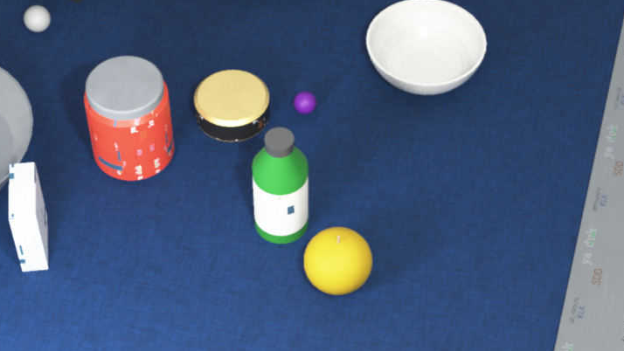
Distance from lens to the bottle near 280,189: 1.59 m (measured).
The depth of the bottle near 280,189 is 1.59 m.
